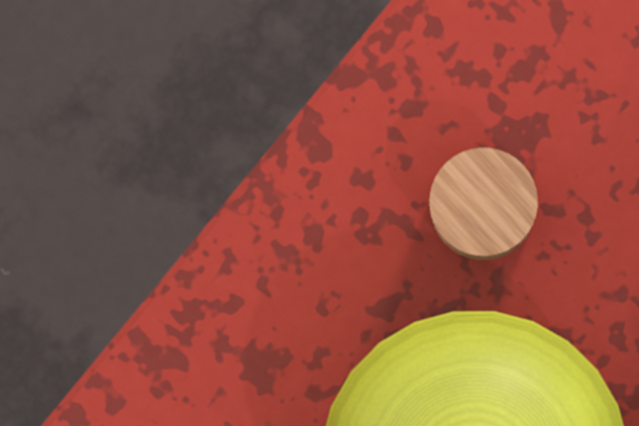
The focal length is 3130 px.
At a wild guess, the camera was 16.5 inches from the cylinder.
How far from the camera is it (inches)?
~30.2 inches.
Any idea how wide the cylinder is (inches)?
~1 inch.
